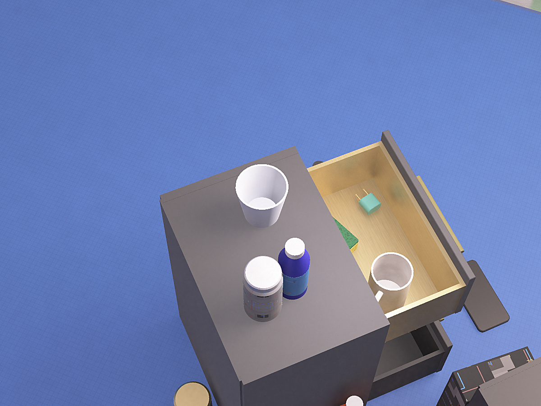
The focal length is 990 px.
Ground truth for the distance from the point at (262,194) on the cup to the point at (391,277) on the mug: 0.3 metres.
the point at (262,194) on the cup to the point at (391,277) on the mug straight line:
0.3 metres.
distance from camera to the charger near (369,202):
1.9 metres.
